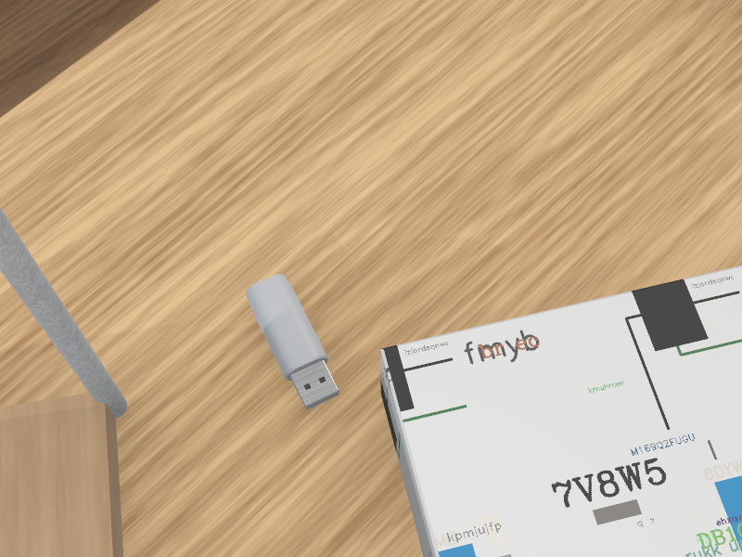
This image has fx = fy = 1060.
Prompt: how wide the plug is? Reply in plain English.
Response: The width across the plug works out to 1.5 cm.

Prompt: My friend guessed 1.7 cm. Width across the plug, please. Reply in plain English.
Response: The true width of the plug is 1.5 cm.

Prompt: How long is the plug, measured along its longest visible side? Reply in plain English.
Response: Along its longest axis, the plug measures 4.7 cm.

